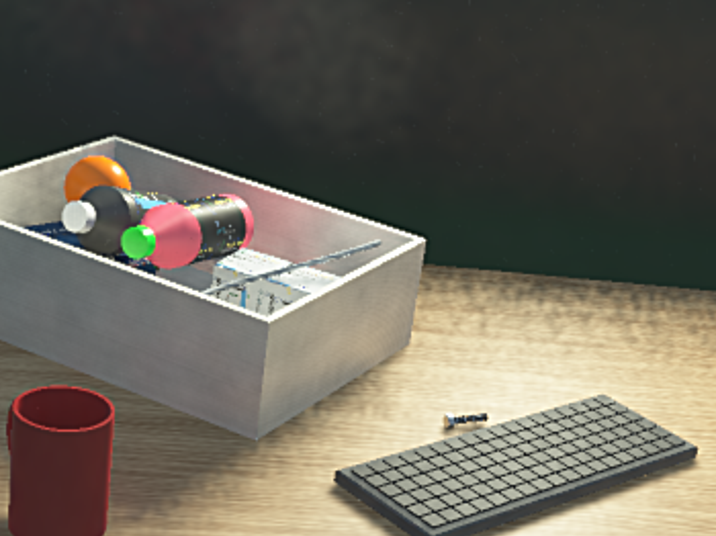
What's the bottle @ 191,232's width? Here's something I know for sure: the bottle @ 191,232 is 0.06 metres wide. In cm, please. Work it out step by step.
Actual size = 6.0 cm (your figure)
There's nothing to calculate: the width is 6.0 cm.
